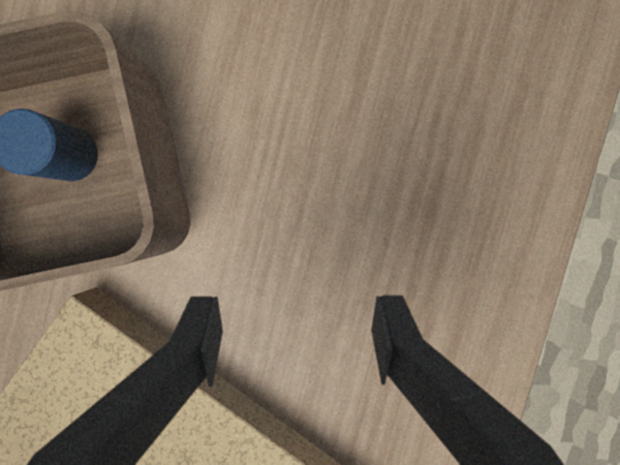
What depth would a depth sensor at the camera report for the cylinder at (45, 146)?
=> Close to 20.9 cm.
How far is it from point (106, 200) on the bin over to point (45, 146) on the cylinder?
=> The distance is about 5.2 cm.
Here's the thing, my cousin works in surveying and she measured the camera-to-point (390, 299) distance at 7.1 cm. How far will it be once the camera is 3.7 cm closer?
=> It works out to 3.4 cm.
